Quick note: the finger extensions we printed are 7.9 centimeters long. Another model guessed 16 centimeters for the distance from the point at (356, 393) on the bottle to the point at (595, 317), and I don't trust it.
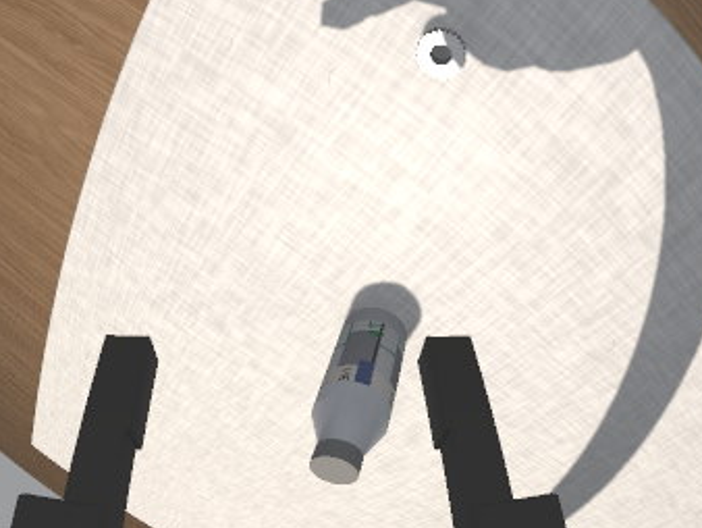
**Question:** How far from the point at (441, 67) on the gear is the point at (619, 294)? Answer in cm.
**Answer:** 19.6 centimeters

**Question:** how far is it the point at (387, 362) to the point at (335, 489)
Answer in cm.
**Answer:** 27.7 centimeters

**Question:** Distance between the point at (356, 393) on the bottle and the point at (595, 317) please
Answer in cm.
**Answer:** 17.9 centimeters

